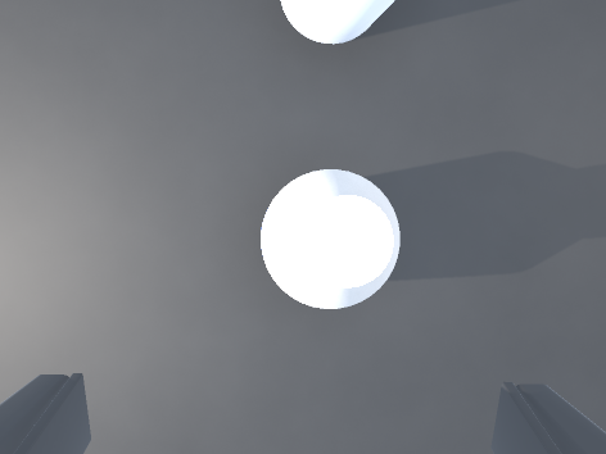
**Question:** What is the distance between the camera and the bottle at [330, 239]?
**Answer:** 170 millimeters

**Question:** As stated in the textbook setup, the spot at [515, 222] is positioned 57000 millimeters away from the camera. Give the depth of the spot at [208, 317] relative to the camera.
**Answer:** 297 millimeters

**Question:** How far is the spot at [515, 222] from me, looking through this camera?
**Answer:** It looks closer to 312 millimeters, so I'd double-check that 57000 millimeters.

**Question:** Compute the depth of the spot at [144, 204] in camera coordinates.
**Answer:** 295 millimeters

